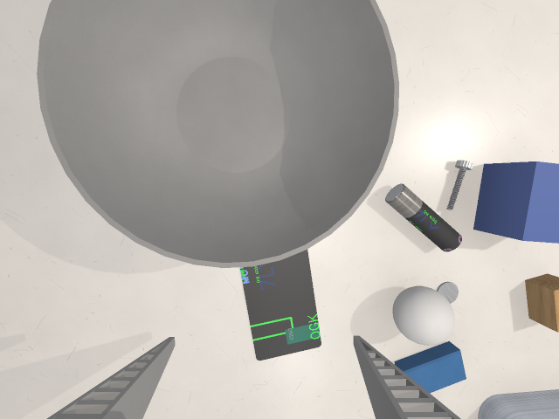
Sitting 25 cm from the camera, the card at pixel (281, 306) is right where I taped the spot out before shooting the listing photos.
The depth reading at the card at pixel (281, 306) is 25 cm.
